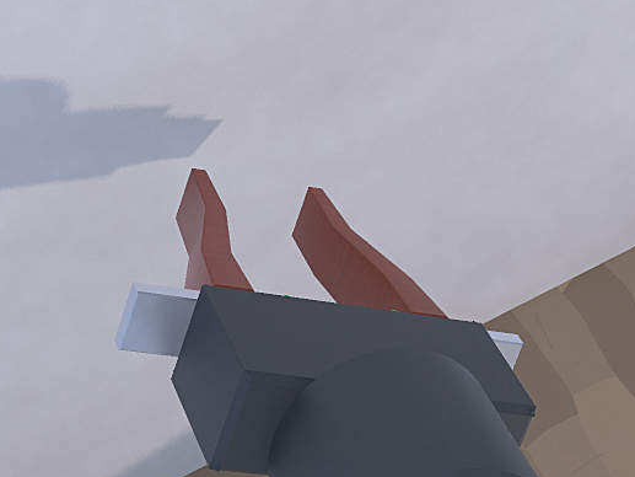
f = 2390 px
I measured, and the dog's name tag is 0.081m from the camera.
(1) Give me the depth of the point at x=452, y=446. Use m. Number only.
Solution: 0.596
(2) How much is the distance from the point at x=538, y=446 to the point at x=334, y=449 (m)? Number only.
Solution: 0.514
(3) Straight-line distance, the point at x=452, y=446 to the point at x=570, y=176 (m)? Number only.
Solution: 0.436
